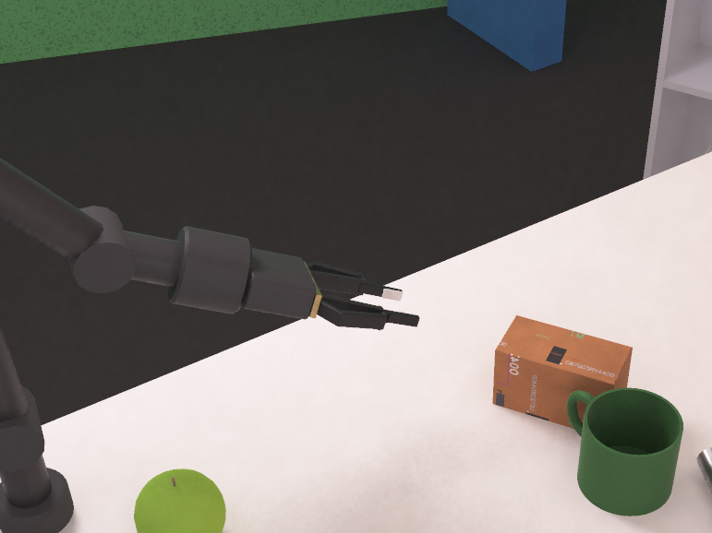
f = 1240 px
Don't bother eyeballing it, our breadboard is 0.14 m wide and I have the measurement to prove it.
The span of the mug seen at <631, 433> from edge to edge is 0.1 m.
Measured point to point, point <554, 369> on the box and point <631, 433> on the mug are 0.1 m apart.
